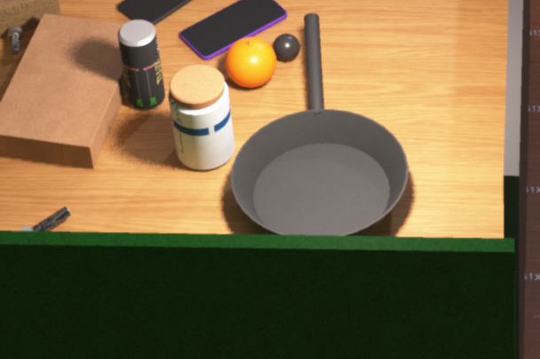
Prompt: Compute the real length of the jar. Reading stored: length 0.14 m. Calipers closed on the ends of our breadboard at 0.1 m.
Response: 0.14 m.

